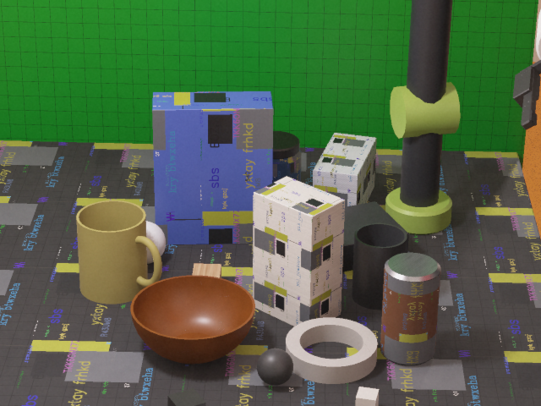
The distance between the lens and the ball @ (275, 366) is 1.7 m.
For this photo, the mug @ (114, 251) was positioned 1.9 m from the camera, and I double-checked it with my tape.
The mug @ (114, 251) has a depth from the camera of 1.9 m.
